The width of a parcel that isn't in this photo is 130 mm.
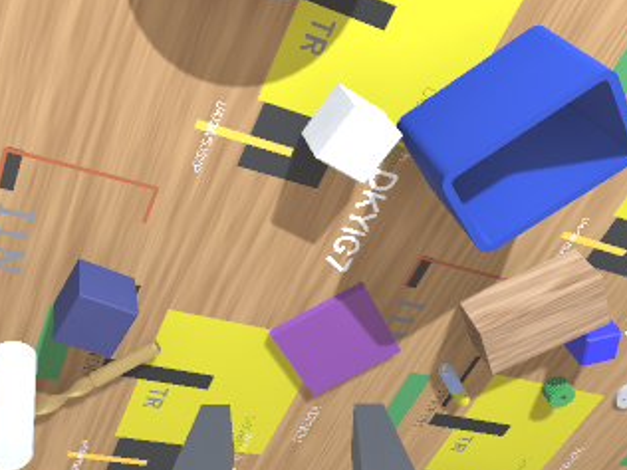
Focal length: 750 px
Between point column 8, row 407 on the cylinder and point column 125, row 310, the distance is 84 mm.
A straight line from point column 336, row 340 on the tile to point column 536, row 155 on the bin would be 174 mm long.
